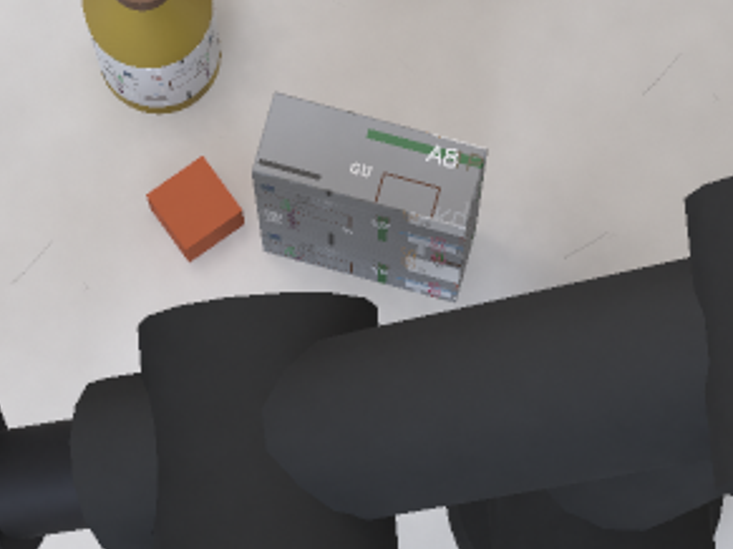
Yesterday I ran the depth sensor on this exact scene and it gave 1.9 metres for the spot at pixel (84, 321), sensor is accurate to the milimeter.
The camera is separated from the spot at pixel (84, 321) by 1.9 metres.
